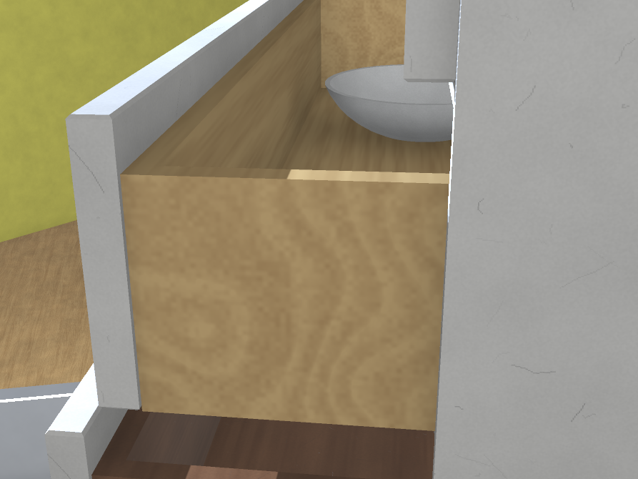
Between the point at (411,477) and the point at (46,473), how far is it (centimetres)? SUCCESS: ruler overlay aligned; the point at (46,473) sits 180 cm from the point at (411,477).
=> 180
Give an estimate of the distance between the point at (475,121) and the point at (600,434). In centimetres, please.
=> 9.4
